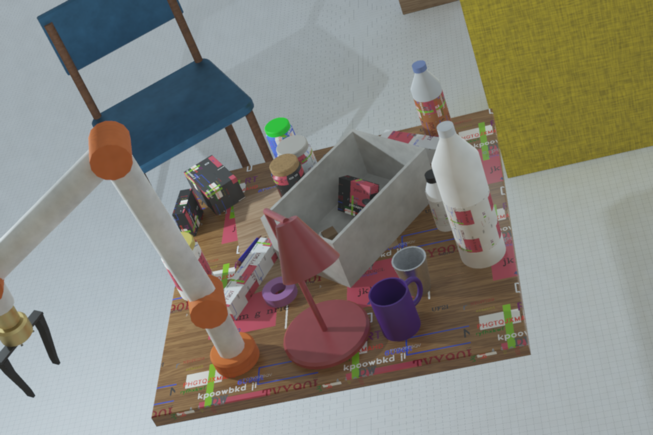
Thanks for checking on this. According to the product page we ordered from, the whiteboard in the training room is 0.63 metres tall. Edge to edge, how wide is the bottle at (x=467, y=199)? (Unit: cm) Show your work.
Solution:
Depth: about 210.8 cm
Edge pixels: (443, 201), (488, 187)
Span in pixels = sqrt((488 - 443)^2 + (201 - 187)^2) = 47 px
Focal length: about 1160 px
True span = depth * span in pixels / focal length = 210.8 * 47 / 1160 = 8.5 cm
